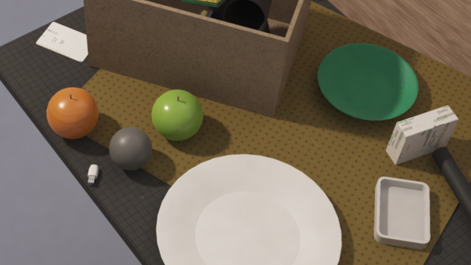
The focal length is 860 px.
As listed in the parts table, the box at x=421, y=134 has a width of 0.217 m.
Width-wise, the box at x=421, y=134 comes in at 0.217 m.
